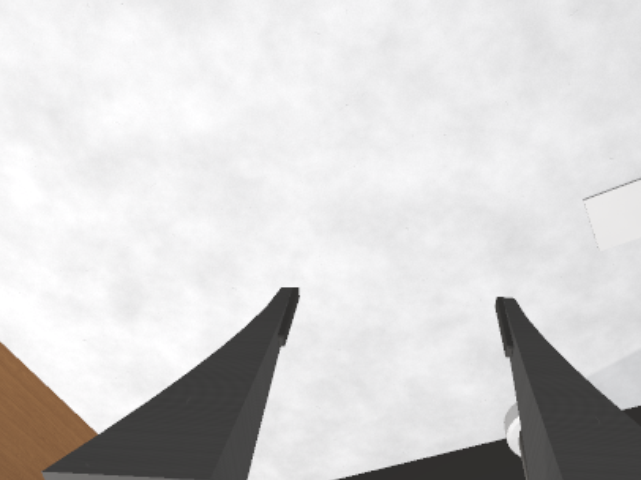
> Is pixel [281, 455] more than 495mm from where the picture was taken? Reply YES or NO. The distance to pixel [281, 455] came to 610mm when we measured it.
YES
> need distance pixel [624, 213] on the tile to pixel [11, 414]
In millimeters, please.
2326mm
